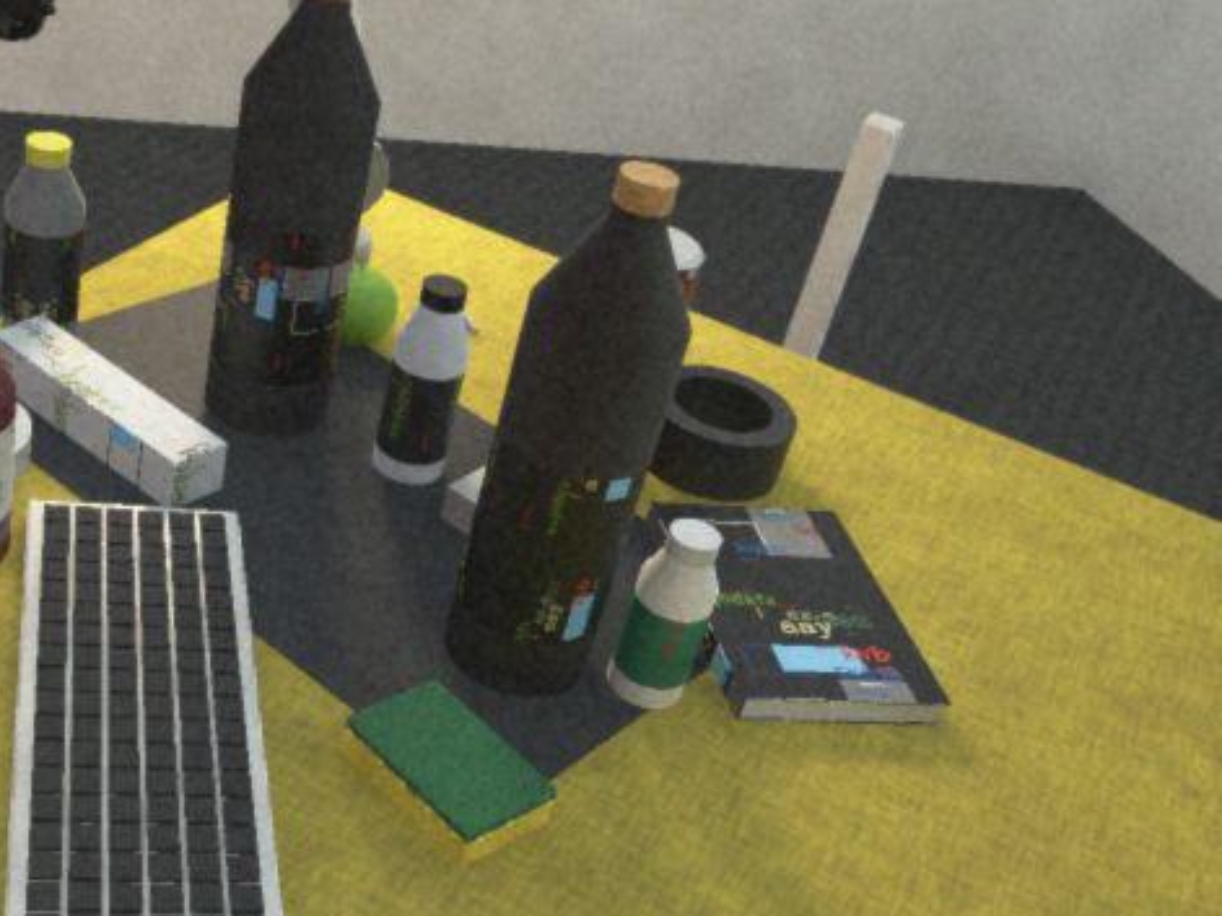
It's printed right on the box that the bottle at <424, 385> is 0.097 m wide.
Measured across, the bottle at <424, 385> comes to 0.097 m.
